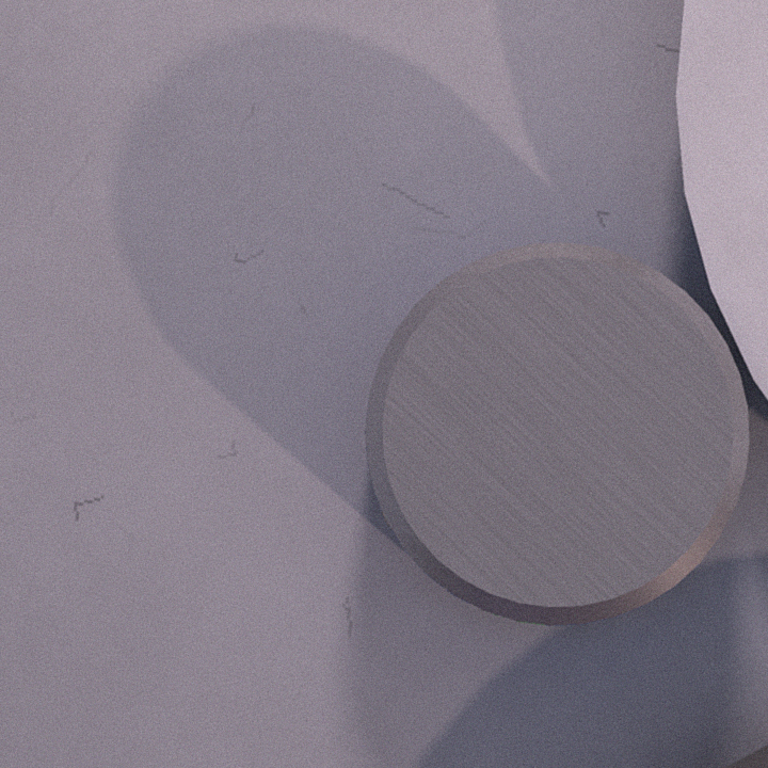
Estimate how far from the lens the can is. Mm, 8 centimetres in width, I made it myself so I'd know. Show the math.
Physical span = 8.0 cm (as stated)
Edge pixels: (374, 375), (739, 492)
Span in pixels = sqrt((739 - 374)^2 + (492 - 375)^2) = 383 px
Focal length ≈ 1920 px
Depth = focal length * physical span / span in pixels = 1920 * 8.0 / 383 = 40.1 cm
